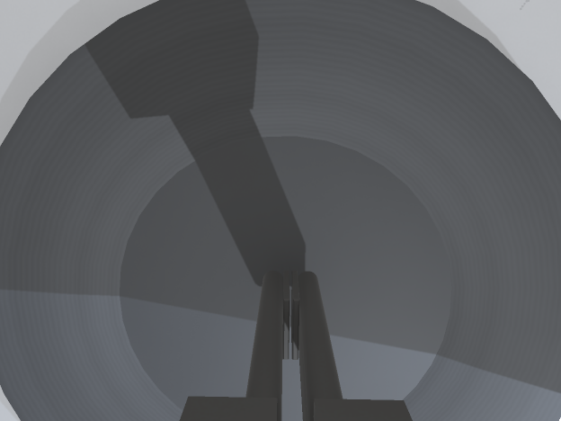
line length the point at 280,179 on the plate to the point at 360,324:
76 mm
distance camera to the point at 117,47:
137 mm
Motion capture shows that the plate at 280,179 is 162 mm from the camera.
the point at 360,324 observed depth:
176 mm
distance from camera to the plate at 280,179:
162 mm
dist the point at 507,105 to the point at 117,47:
147 mm
